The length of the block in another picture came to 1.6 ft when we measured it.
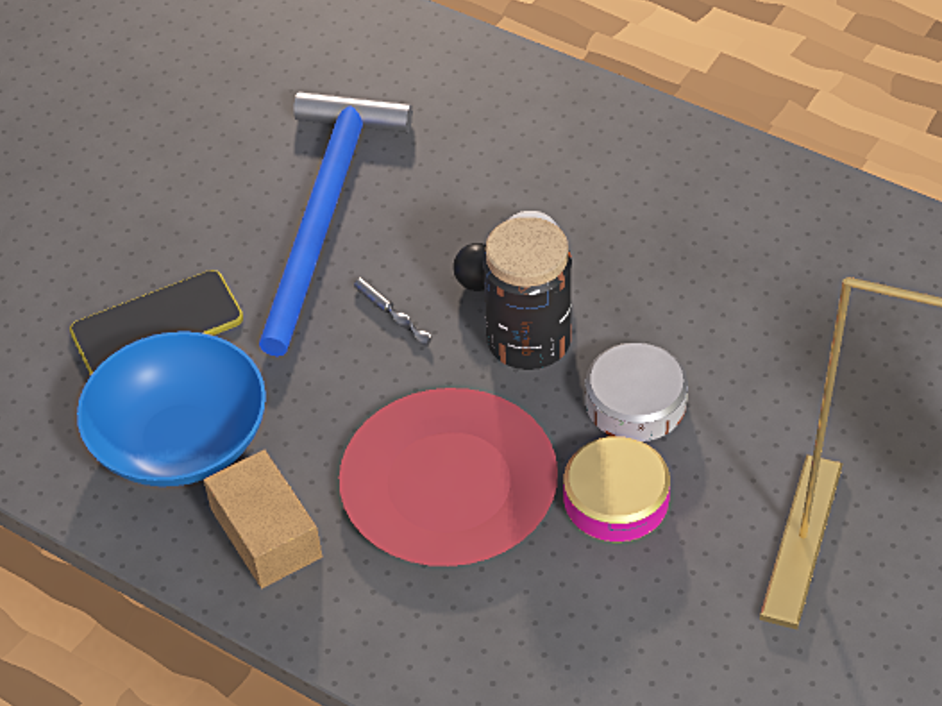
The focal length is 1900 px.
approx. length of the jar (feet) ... 0.4
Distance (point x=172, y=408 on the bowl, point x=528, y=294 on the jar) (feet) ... 1.1
